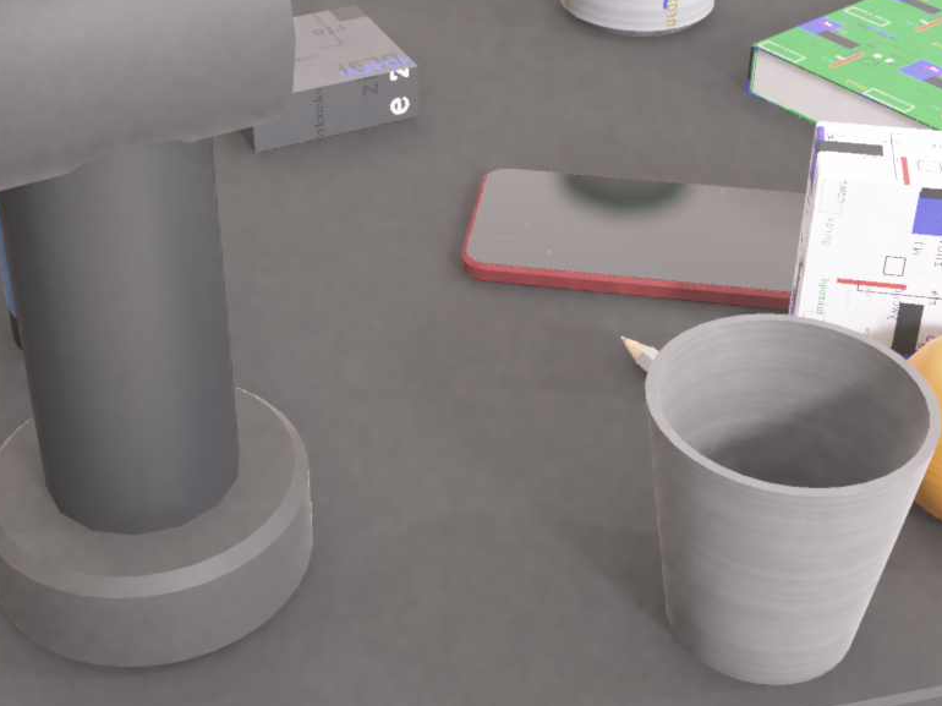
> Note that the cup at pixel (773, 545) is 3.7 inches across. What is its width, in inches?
3.7
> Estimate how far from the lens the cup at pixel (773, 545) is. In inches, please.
22
